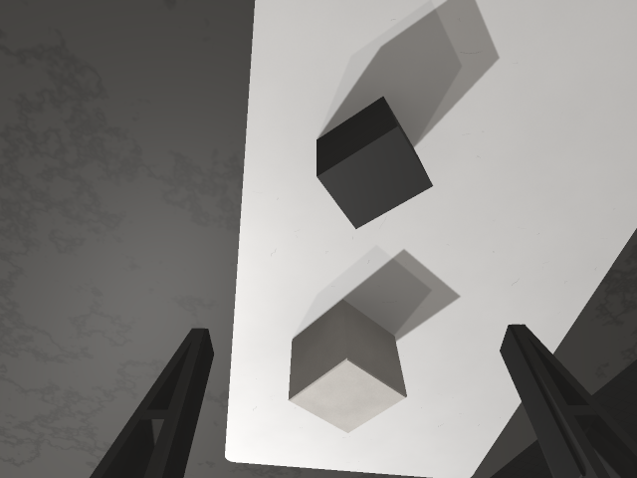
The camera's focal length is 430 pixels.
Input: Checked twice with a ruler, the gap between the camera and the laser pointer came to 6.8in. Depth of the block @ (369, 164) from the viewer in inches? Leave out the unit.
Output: 7.9
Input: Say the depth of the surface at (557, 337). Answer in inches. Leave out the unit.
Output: 13.1
